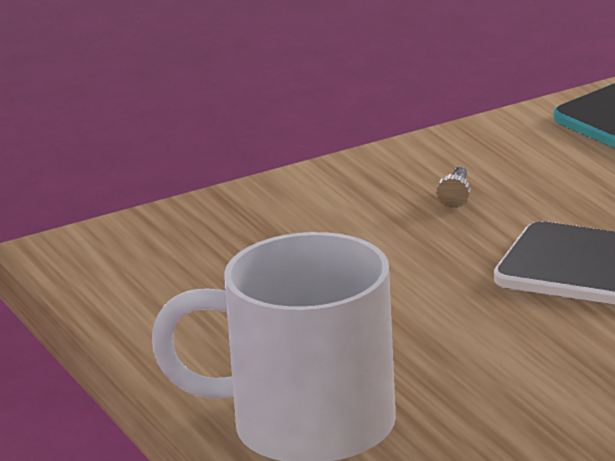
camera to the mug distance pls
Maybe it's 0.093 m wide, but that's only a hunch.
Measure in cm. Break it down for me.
True span ≈ 11.4 cm
Edge pixels: (154, 354), (392, 344)
Span in the image = sqrt((392 - 154)^2 + (354 - 344)^2) = 238 px
Focal length ≈ 2400 px
Distance = focal length * true span / span in the image = 2400 * 11.4 / 238 = 115.0 cm
